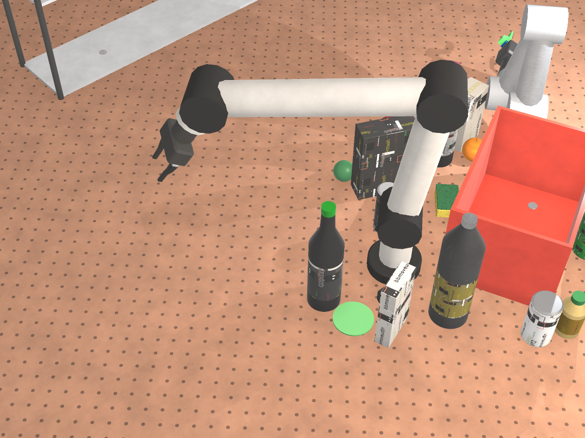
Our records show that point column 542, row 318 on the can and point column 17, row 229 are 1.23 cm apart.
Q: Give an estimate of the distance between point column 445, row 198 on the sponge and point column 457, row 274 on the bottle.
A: About 0.4 meters.
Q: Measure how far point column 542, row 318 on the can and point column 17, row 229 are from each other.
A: About 1.23 meters, going by the photo. Is 1.23 cm a typo?
